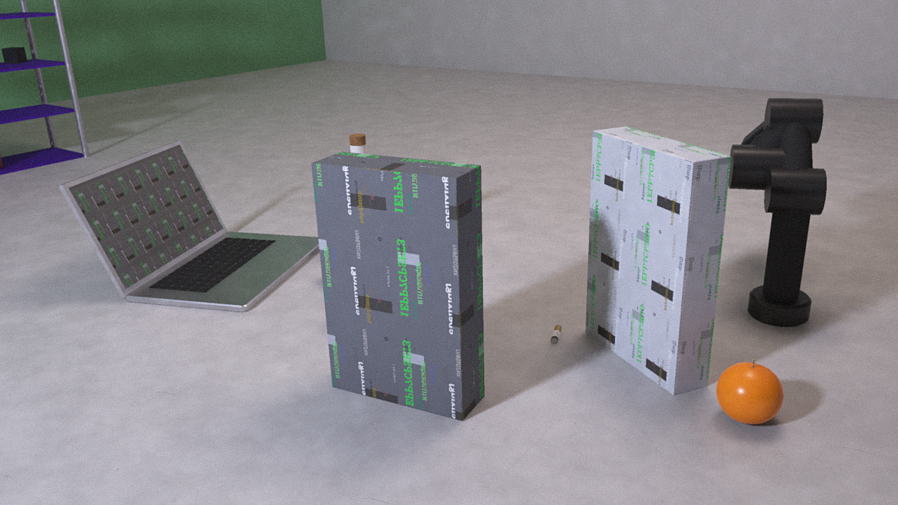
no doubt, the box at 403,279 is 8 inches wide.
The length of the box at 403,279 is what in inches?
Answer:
12.3 inches.
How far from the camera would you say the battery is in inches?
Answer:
44.3 inches.
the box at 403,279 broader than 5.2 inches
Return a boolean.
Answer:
True
